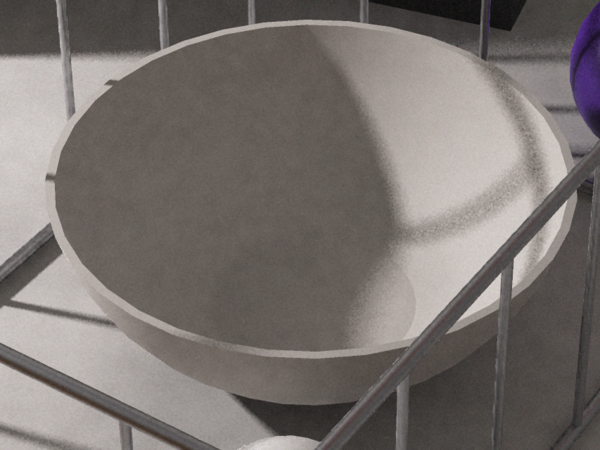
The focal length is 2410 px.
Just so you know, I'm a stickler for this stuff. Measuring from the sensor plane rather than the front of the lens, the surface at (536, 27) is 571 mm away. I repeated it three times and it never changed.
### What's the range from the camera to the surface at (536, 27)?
571 mm

